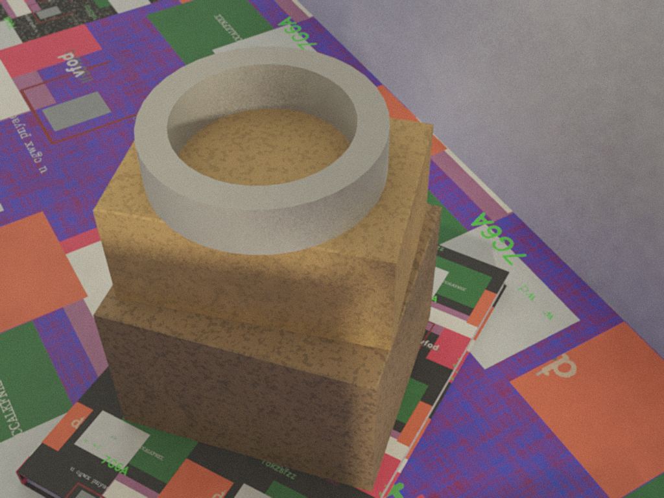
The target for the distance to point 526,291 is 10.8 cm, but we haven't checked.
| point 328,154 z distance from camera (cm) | 40.1 |
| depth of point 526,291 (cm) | 55 |
